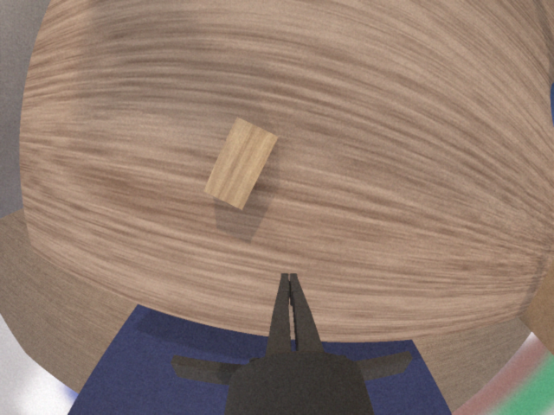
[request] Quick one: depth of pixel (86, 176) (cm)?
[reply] 15.1
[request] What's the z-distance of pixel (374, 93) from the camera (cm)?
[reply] 13.5
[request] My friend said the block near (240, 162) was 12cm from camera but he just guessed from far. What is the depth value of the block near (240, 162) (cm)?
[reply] 13.1
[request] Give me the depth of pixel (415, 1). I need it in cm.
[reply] 10.6
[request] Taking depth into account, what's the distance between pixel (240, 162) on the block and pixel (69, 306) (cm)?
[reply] 195.5
